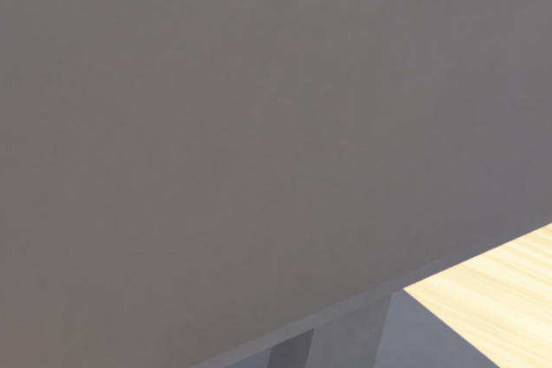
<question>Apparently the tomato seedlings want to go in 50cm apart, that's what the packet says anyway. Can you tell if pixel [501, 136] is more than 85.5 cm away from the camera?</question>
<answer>yes</answer>
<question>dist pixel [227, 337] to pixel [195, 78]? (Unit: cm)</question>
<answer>17.5</answer>
